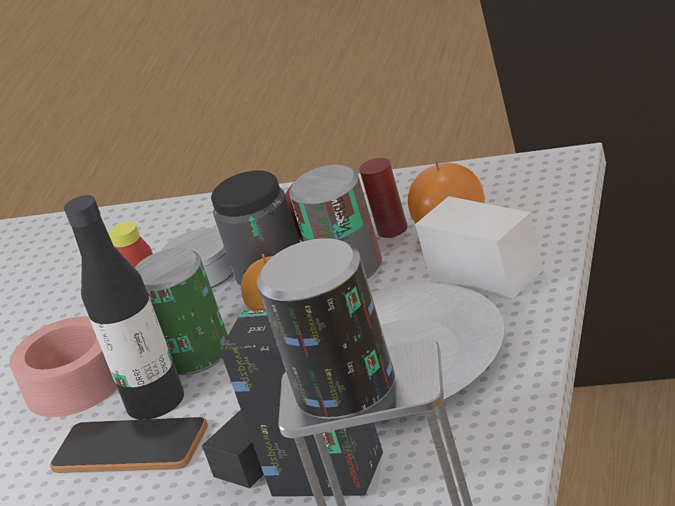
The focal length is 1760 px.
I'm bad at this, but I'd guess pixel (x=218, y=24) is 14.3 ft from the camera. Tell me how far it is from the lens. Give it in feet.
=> 15.6 ft.
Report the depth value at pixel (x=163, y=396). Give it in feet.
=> 5.6 ft.
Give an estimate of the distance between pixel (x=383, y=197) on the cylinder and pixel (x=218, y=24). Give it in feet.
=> 9.7 ft.
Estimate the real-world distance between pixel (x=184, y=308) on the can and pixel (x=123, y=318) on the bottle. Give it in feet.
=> 0.3 ft.
